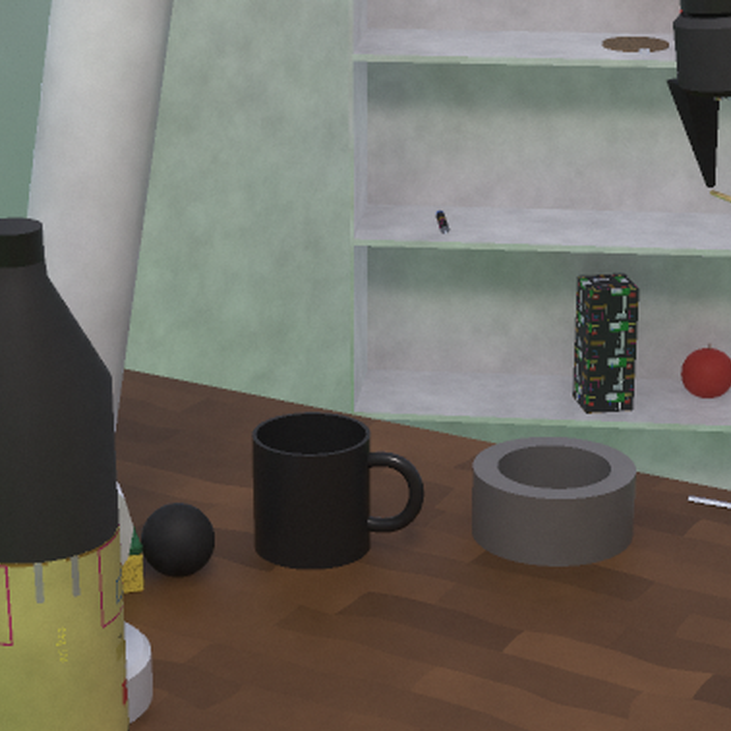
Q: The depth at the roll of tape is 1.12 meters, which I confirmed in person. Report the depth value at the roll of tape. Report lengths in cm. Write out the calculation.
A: Depth ≈ 112.0 cm (from the question)
So the depth is 112.0 cm.
